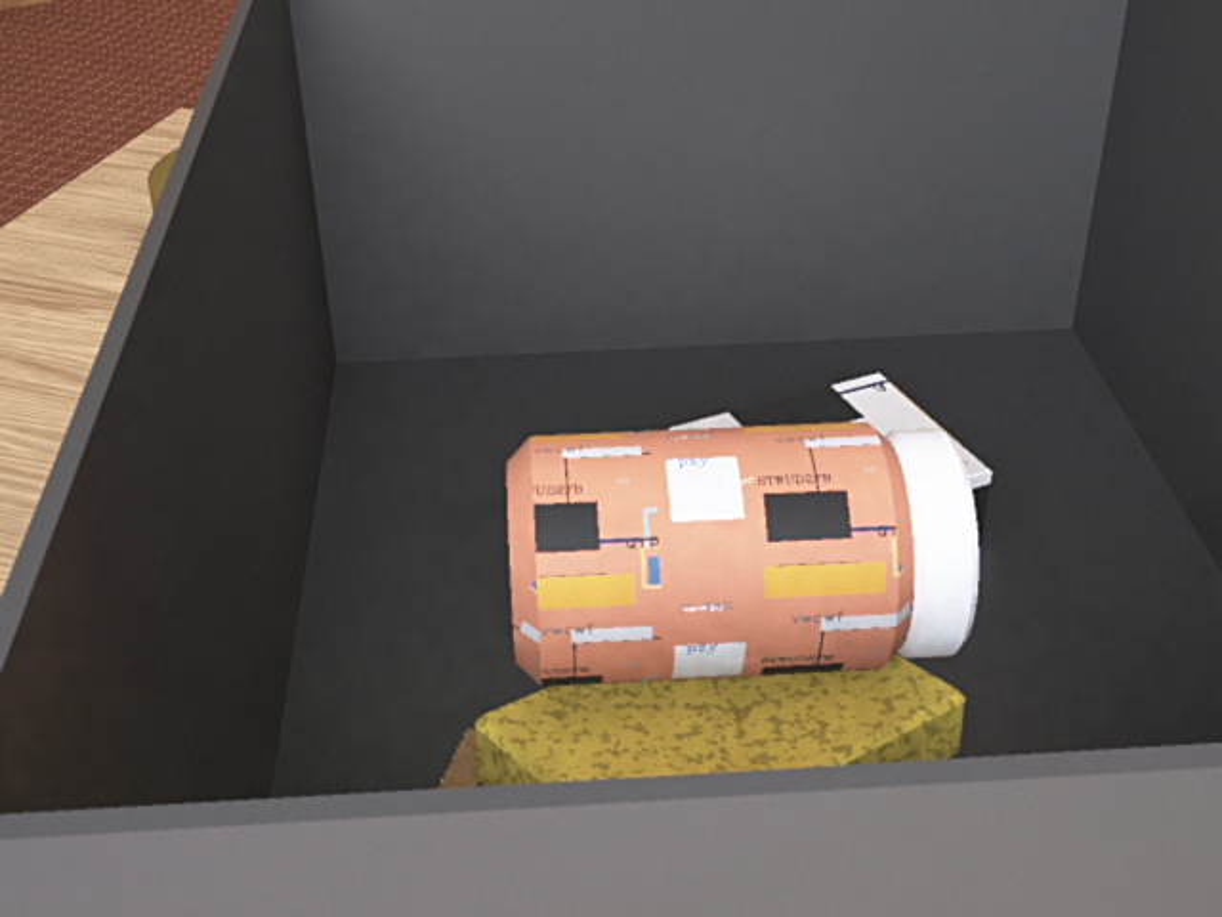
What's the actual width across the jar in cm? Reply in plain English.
roughly 5.9 cm
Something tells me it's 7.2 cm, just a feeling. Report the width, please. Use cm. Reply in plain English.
About 5.9 cm.
